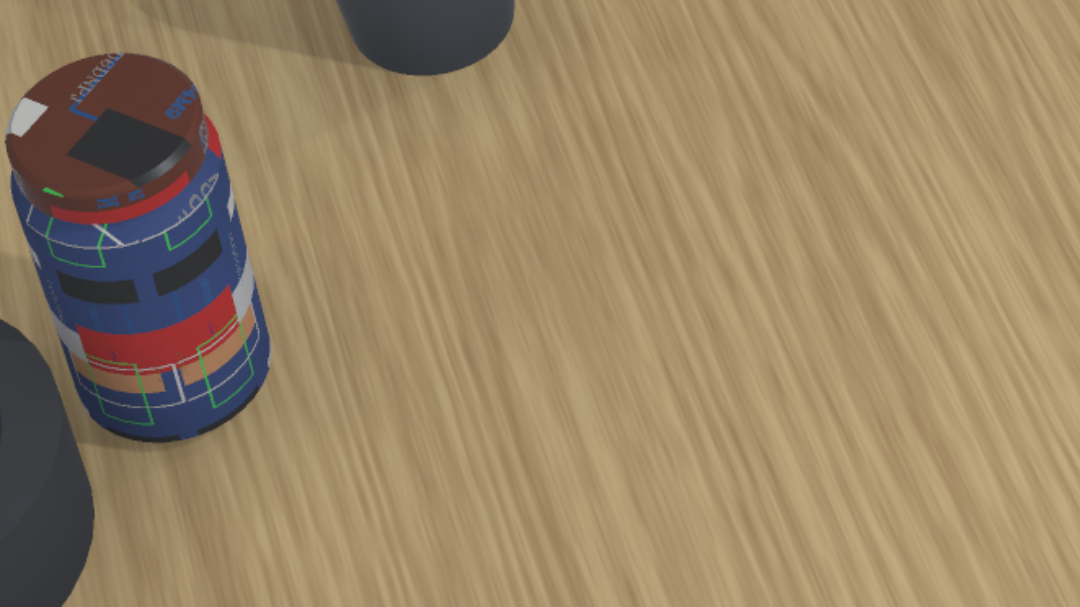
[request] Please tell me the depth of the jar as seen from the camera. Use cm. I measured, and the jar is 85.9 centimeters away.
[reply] 85.9 centimeters.
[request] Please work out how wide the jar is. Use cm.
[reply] 5.9 centimeters.
